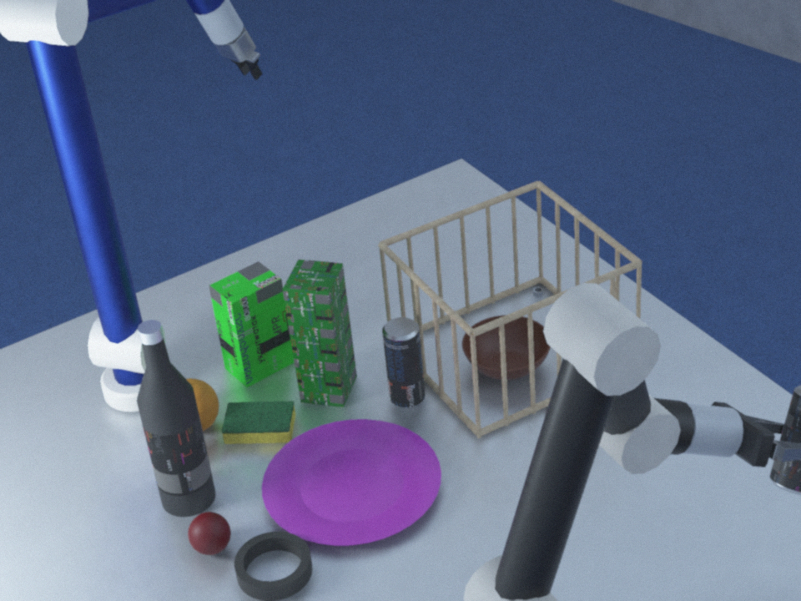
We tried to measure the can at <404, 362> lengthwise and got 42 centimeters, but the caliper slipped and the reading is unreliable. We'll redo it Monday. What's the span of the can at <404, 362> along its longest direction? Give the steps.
Depth ≈ 214.9 cm
Edge pixels: (399, 317), (407, 408)
Apparent size = sqrt((407 - 399)^2 + (408 - 317)^2) = 91 px
Focal length ≈ 1490 px
Actual size = depth * apparent size / focal length = 214.9 * 91 / 1490 = 13.1 cm
